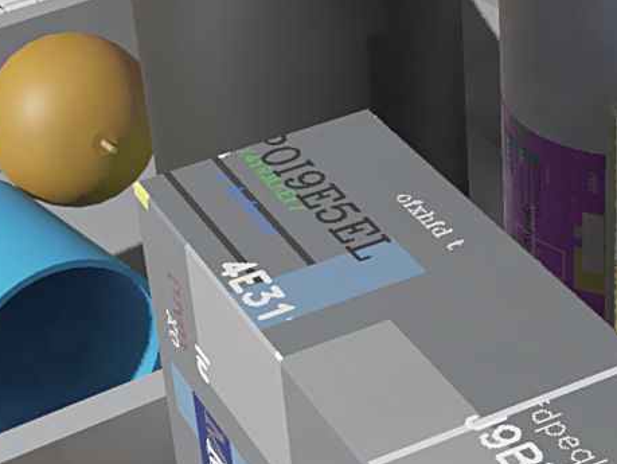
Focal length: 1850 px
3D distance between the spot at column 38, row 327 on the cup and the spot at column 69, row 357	2 cm
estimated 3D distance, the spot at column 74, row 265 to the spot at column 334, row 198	26 cm
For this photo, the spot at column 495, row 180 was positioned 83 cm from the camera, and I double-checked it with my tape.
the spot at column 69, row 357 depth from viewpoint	73 cm
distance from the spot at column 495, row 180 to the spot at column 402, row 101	36 cm
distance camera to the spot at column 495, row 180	83 cm
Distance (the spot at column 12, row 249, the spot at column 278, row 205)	27 cm
